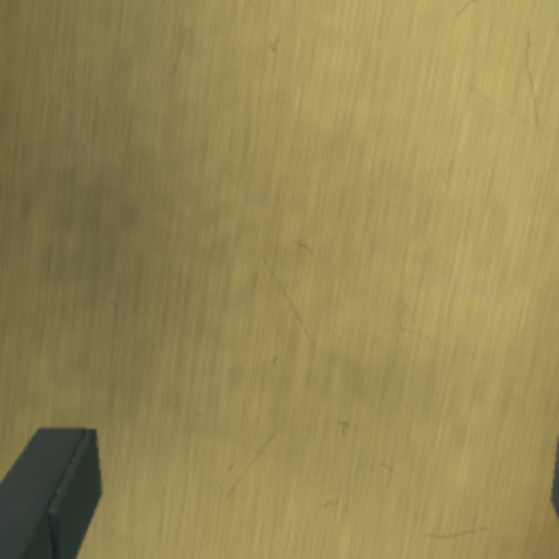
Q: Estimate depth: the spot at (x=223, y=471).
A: about 17.2 cm
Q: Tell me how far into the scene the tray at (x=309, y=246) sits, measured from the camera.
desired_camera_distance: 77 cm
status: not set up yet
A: about 16.5 cm
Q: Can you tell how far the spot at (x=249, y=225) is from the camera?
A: about 16.3 cm
